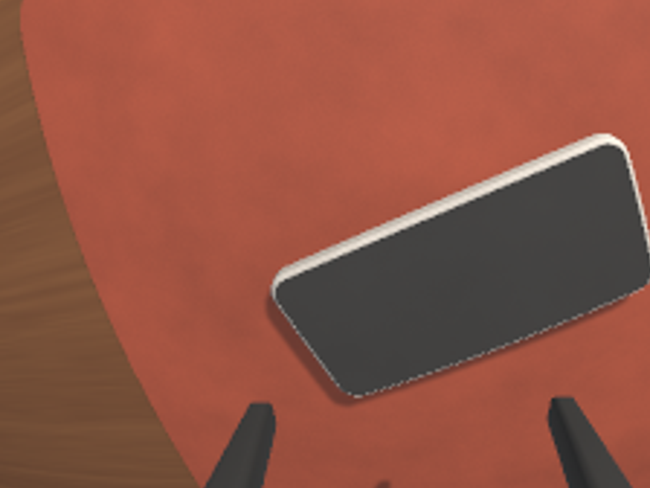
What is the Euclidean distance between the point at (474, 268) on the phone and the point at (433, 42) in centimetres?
They're about 8.2 centimetres apart.

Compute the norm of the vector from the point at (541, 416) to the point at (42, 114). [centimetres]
My estimate is 26.5 centimetres.

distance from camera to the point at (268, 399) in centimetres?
Around 23.4 centimetres.

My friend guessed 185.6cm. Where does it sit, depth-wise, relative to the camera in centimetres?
It's roughly 23.4 centimetres from the lens.

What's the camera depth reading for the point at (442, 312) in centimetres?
Close to 18.7 centimetres.

